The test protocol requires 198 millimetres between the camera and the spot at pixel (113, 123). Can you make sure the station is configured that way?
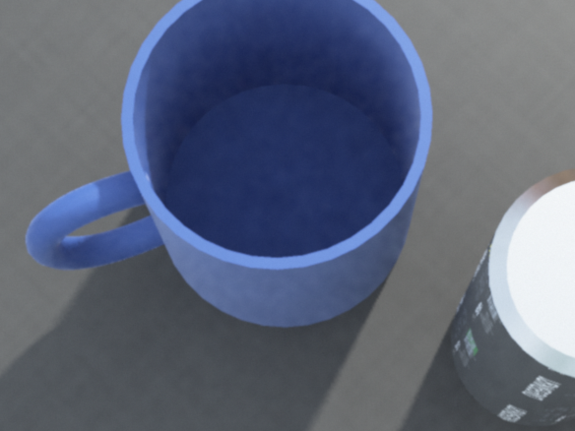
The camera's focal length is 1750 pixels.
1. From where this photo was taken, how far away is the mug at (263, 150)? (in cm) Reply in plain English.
It's 56.4 cm away.
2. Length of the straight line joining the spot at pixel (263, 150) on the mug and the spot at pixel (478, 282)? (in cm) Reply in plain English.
That's roughly 12.8 cm.
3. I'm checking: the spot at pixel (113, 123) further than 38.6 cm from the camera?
yes
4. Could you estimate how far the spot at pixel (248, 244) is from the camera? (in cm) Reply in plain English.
Close to 55.8 cm.
